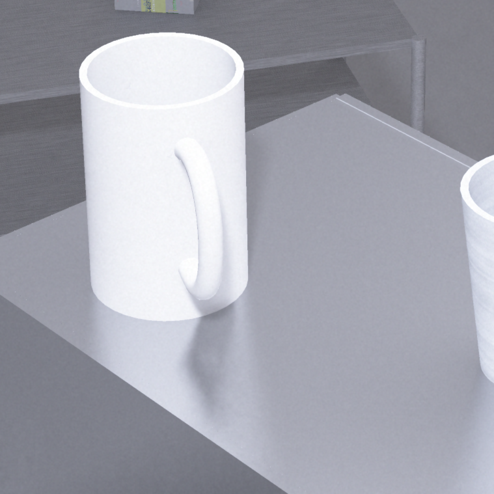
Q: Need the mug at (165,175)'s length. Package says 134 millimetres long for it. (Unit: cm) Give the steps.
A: Actual span = 13.4 cm (as stated)
There's nothing to calculate: the length is 13.4 cm.
